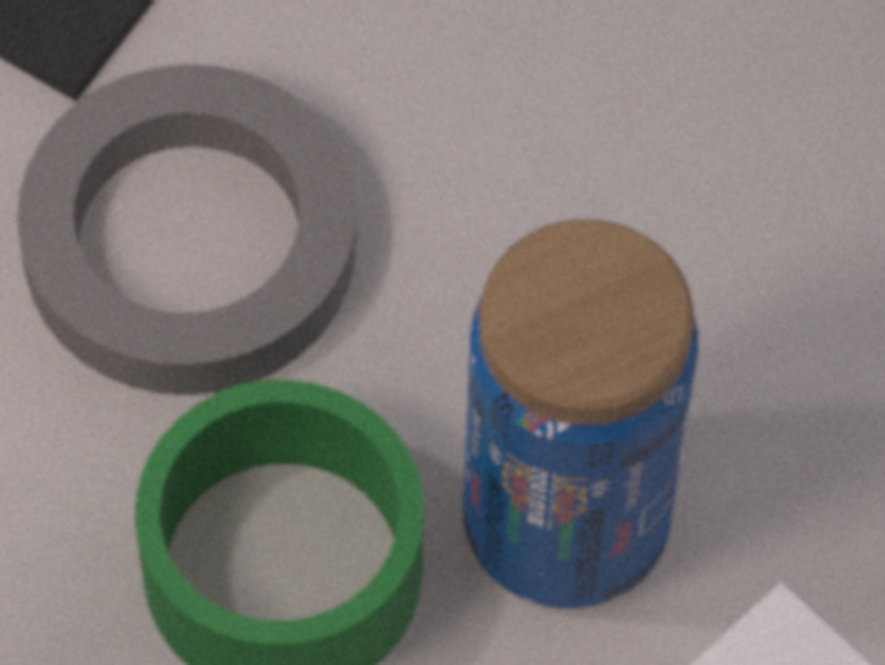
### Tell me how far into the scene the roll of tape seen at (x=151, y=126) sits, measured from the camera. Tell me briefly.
Around 137.5 centimetres.

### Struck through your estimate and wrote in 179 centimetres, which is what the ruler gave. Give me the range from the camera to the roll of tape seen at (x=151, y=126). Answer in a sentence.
That's 179 centimetres.

